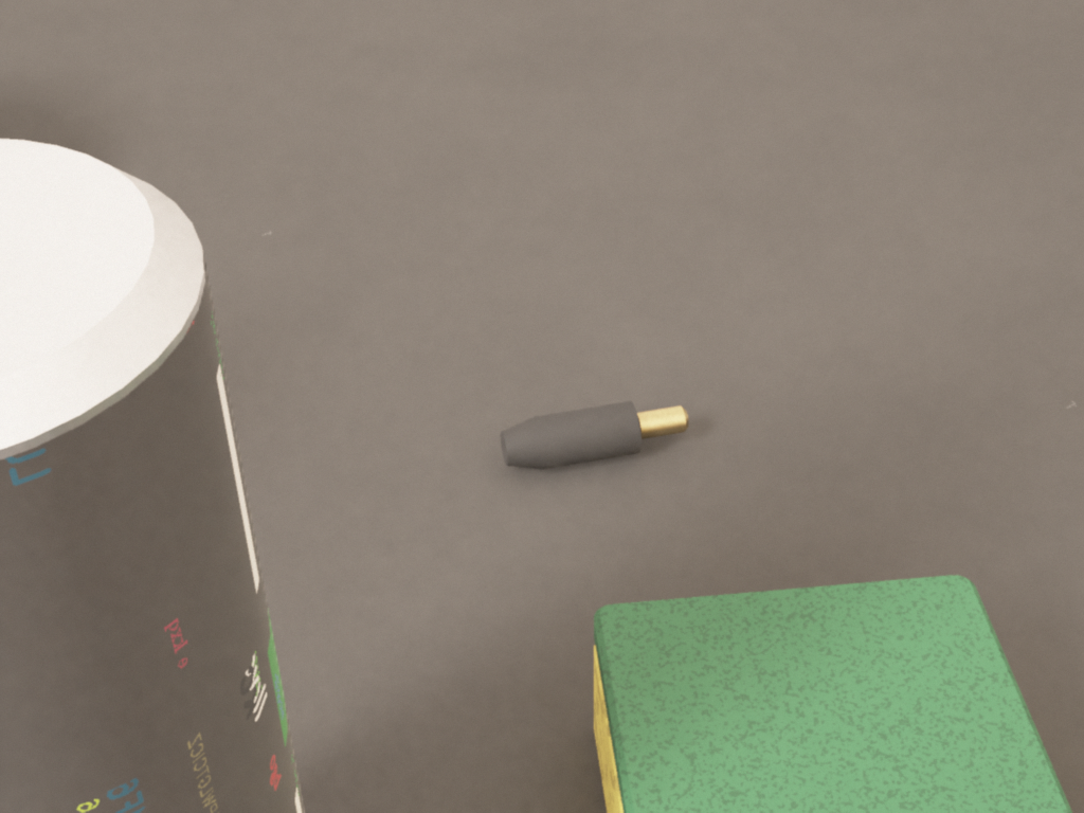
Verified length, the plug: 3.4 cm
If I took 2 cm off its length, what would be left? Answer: It works out to 1.4 cm.
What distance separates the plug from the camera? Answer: The camera is 28.5 cm from the plug.
